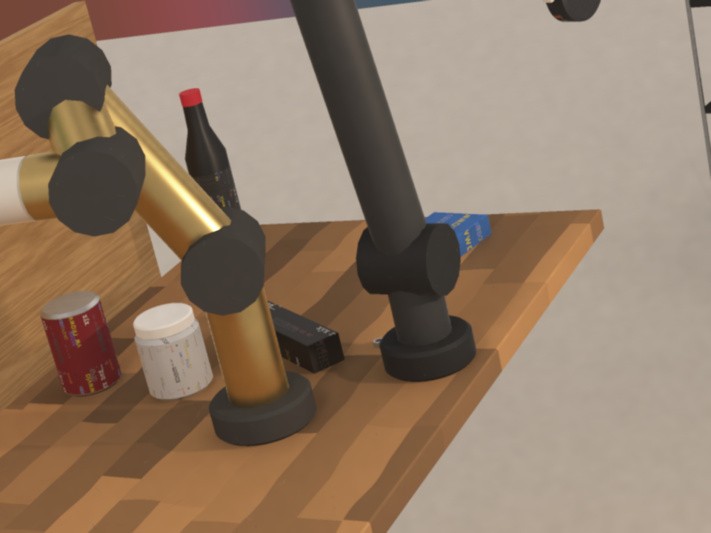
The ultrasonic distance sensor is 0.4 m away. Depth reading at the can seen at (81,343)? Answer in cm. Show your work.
Actual span ~ 7.1 cm
Endpoints: (52, 352), (109, 335)
Span in pixels = sqrt((109 - 52)**2 + (352 - 335)**2) = 59 px
Focal length ~ 1590 px
Distance = focal length * actual span / span in pixels = 1590 * 7.1 / 59 = 191.3 cm
